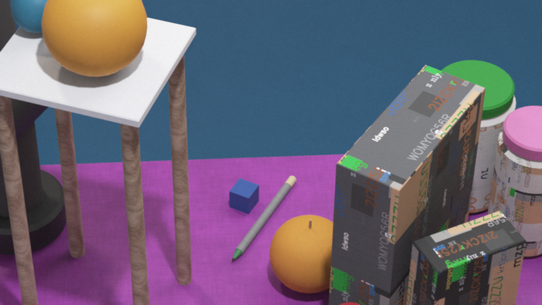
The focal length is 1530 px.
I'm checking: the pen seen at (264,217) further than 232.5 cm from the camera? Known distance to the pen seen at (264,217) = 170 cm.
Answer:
nope
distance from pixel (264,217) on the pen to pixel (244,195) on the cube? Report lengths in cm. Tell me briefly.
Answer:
It comes to 3.3 cm.
